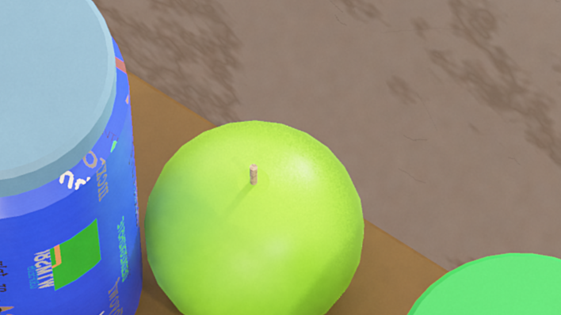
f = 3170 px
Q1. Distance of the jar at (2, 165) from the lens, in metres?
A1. 0.943

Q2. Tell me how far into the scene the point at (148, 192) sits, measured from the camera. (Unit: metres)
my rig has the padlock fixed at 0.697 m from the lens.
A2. 1.11

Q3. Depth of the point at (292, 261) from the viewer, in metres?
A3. 1.032

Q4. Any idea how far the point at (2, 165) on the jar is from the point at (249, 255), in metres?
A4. 0.116

